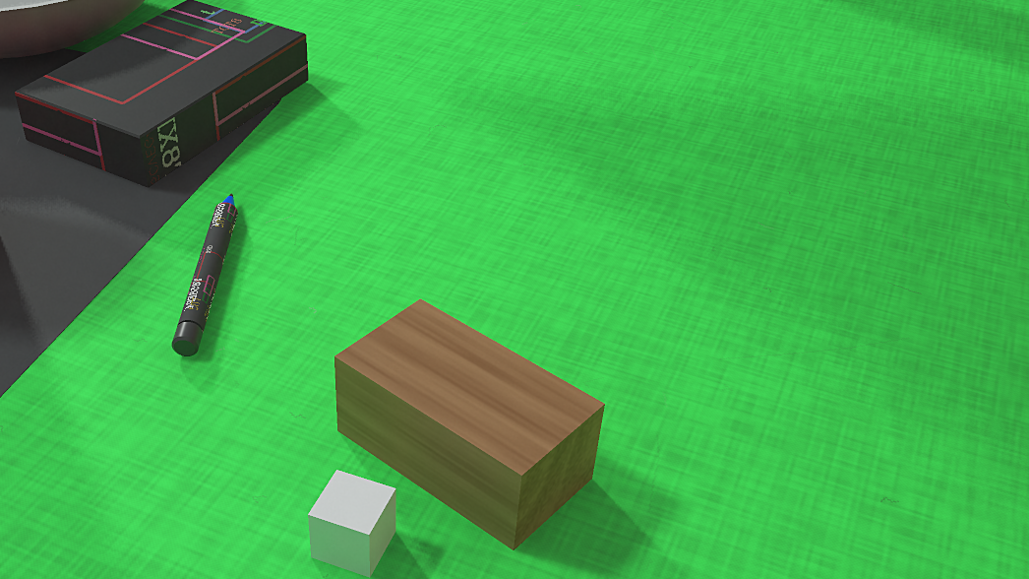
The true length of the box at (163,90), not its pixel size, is 12.6cm.
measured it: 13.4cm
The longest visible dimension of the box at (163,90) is 13.4cm.
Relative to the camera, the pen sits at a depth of 45cm.
